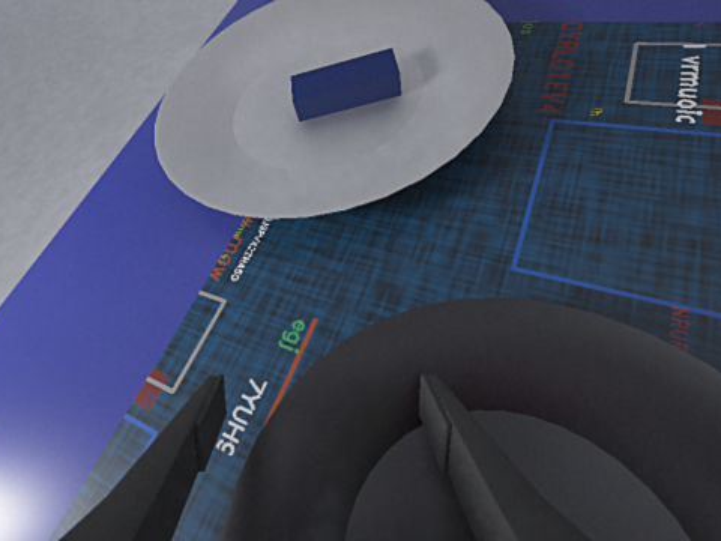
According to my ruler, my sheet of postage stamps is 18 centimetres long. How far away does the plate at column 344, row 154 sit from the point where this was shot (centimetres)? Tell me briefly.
Roughly 23 centimetres from the viewpoint.
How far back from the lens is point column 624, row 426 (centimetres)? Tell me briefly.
Maybe 14.1 centimetres.
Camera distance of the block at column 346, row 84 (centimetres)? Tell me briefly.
Approximately 23.7 centimetres.
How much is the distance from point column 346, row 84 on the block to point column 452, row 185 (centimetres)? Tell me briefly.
Around 9.1 centimetres, point to point.
